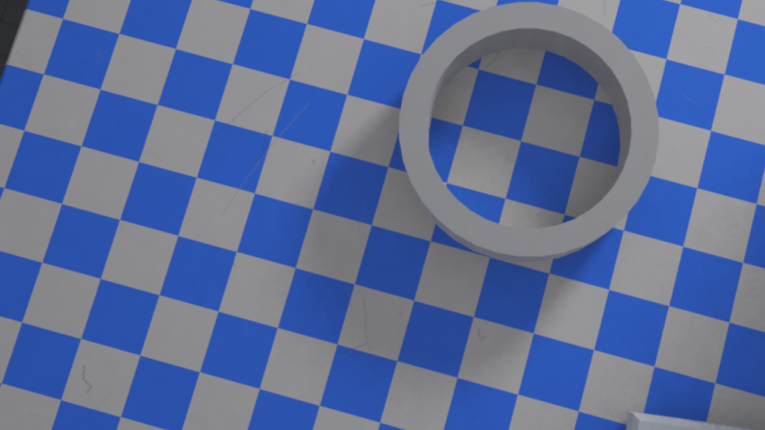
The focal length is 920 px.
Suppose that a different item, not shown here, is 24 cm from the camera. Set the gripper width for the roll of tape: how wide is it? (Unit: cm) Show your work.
Depth ≈ 33.9 cm
Endpoints: (399, 132), (658, 132)
Size in the image = 658 − 399 = 259 px
True size = depth × size in the image ÷ focal length = 33.9 × 259 ÷ 920 = 9.5 cm
